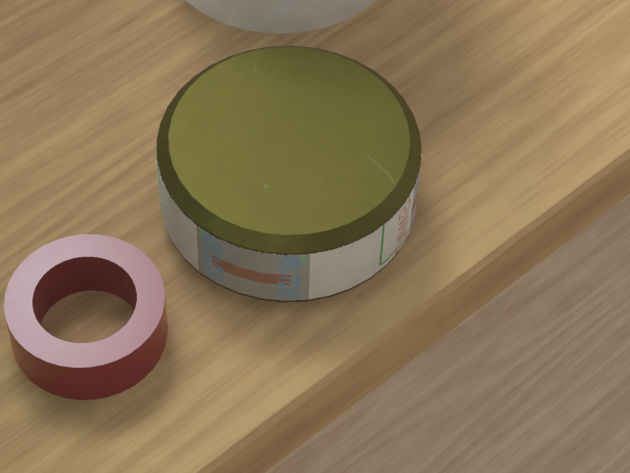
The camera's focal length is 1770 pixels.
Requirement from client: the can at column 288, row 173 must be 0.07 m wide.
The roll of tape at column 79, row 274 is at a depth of 0.56 m.
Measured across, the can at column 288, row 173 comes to 0.08 m.
